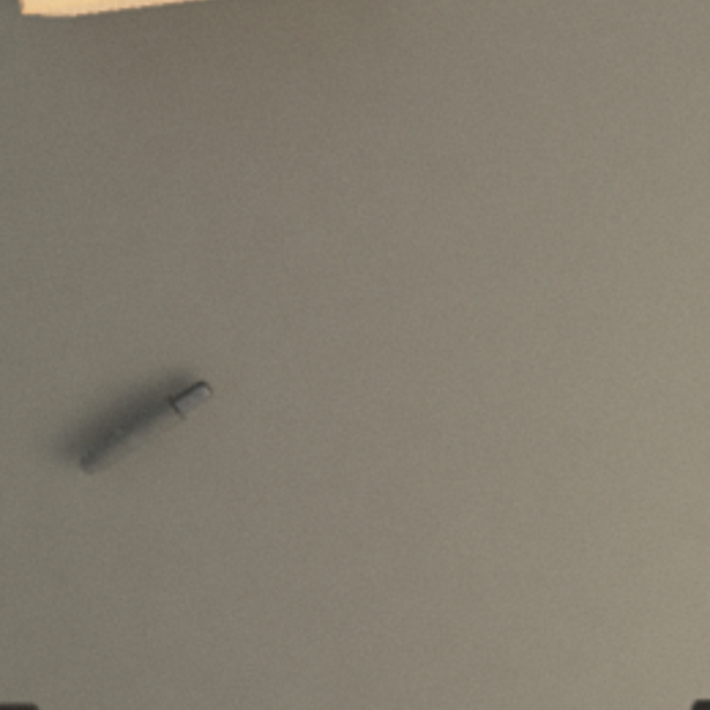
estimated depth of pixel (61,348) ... 254 millimetres
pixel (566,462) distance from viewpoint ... 281 millimetres
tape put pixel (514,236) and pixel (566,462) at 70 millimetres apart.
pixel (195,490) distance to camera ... 265 millimetres
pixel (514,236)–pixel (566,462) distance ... 70 millimetres
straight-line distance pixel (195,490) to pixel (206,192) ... 85 millimetres
